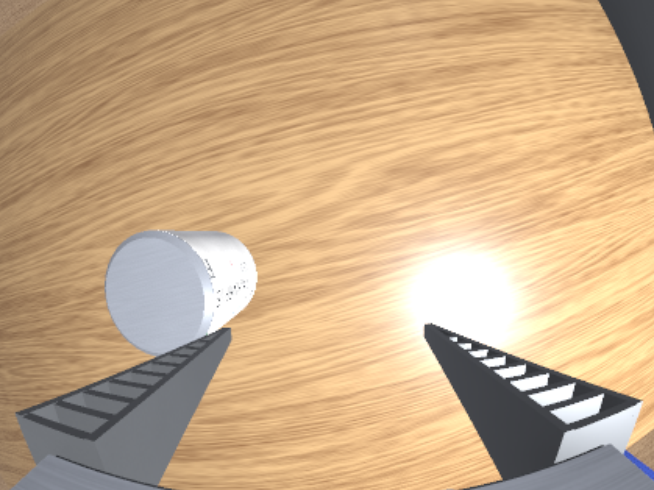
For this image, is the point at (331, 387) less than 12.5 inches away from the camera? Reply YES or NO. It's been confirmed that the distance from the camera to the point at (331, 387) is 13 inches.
NO.
